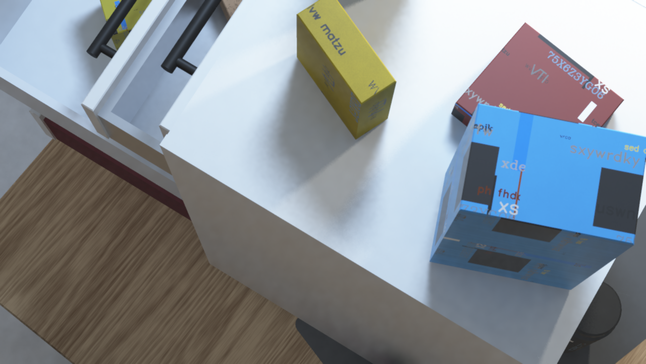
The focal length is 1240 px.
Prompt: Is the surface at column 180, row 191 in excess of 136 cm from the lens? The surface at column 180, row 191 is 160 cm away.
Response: Yes.

